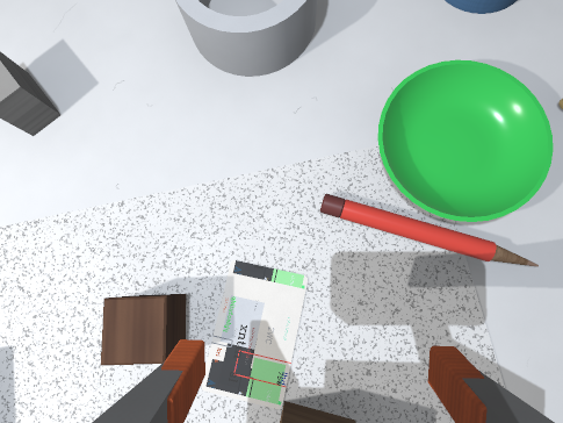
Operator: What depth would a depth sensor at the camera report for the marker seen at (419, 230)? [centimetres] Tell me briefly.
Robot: Somewhere near 22.6 centimeters.
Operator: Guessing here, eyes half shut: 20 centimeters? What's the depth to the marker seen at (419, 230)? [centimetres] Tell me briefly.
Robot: 22.6 centimeters, roughly.
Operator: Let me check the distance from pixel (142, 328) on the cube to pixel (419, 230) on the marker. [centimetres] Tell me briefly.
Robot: Around 17.9 centimeters, point to point.
